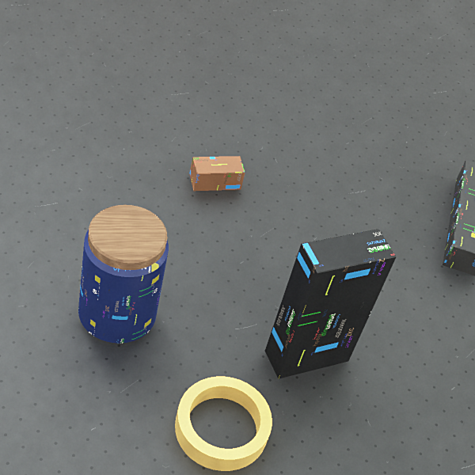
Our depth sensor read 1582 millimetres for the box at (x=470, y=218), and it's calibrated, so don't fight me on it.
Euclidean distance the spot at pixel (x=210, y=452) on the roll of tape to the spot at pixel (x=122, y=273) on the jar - 258 millimetres
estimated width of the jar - 108 millimetres
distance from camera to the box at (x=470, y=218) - 1582 millimetres
